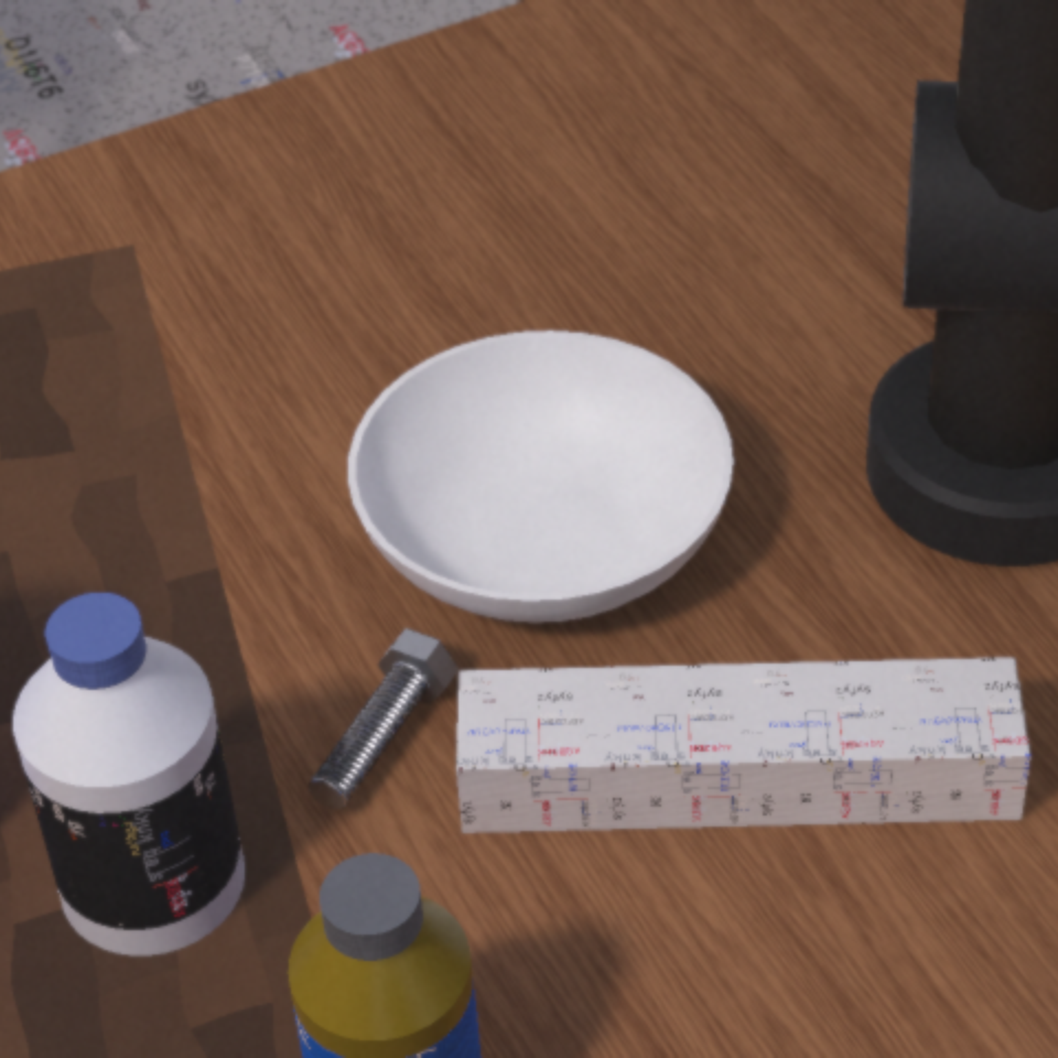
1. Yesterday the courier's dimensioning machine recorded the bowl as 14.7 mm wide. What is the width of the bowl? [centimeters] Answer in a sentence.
About 14.7 centimetres, going by the photo. Is 14.7 mm a typo?
